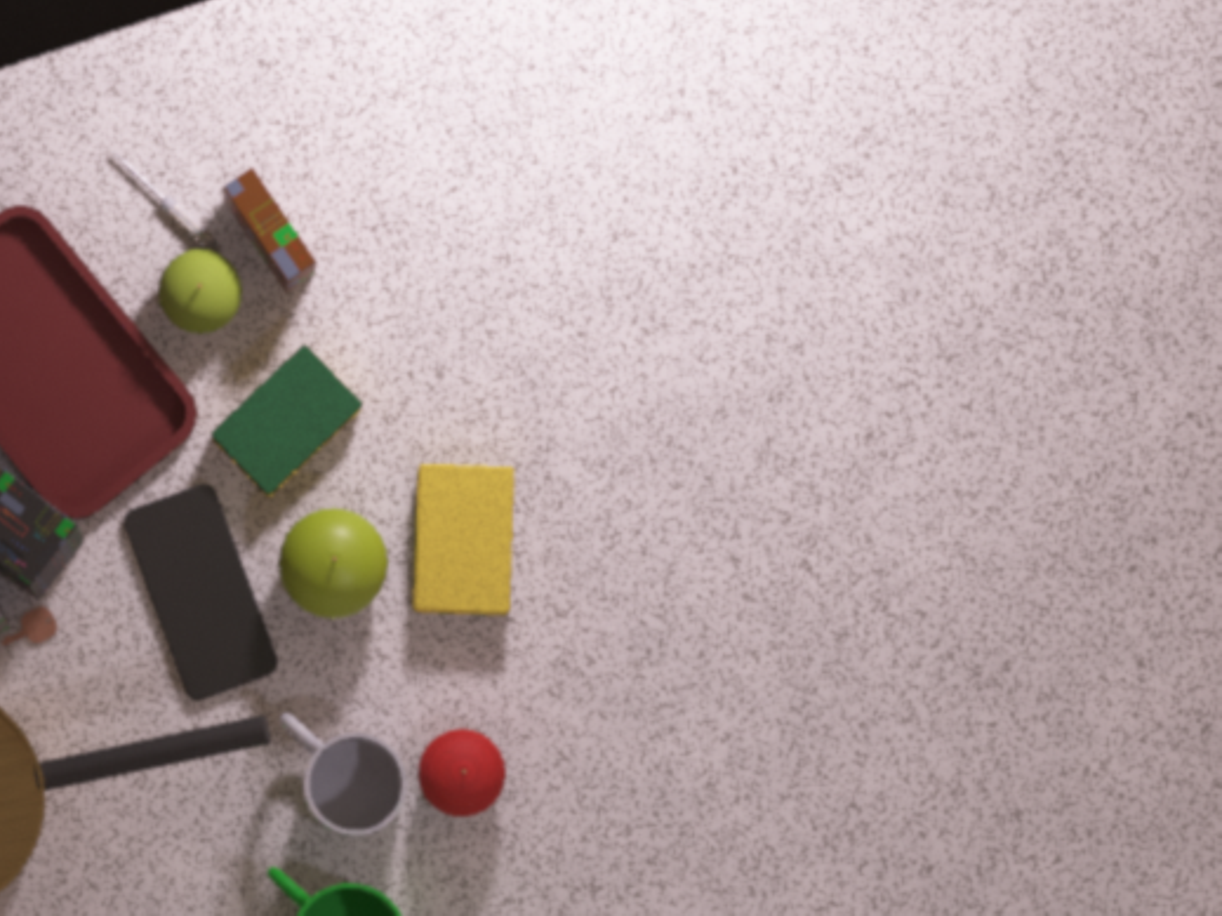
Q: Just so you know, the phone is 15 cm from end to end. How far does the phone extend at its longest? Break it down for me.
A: Actual span = 15.0 cm (your figure)
There's nothing to calculate: the length is 15.0 cm.
